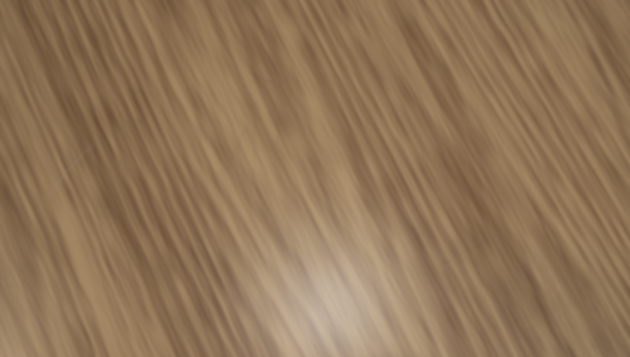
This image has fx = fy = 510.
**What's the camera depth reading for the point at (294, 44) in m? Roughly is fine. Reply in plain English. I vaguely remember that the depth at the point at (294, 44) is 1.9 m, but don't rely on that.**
0.24 m or so.

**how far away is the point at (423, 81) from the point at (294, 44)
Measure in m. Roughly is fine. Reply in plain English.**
Close to 0.06 m.

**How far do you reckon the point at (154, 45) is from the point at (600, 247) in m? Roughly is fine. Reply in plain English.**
It's about 0.22 m.

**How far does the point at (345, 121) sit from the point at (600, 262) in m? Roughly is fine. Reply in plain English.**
My estimate is 0.13 m.

